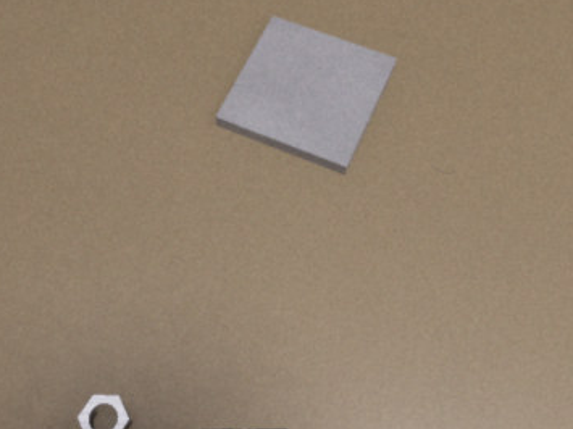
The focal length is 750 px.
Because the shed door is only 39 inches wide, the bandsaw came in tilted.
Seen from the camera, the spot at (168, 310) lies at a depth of 13.8 inches.
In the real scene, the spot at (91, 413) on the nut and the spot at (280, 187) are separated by 5.6 inches, point to point.
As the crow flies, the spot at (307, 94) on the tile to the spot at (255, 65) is 1.3 inches.
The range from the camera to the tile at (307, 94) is 15.5 inches.
